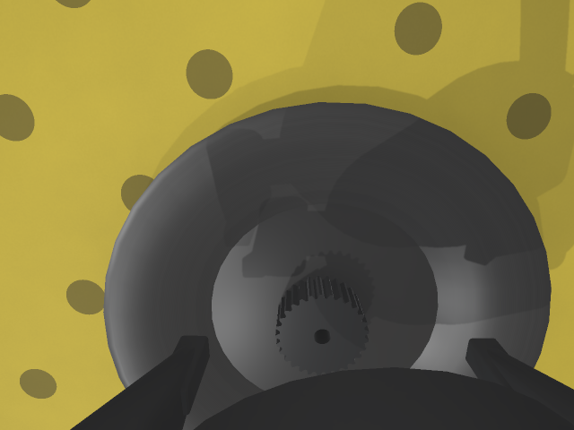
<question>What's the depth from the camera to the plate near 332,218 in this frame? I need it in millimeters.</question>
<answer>140 millimetres</answer>
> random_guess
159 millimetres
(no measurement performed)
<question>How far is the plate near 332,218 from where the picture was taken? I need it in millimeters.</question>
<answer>140 millimetres</answer>
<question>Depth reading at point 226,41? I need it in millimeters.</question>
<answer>127 millimetres</answer>
